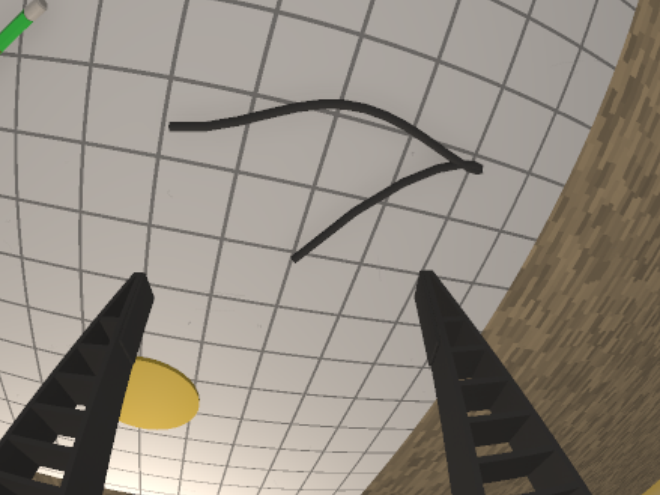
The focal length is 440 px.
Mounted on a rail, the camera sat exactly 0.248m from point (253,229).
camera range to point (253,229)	0.248m
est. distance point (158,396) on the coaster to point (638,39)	1.221m
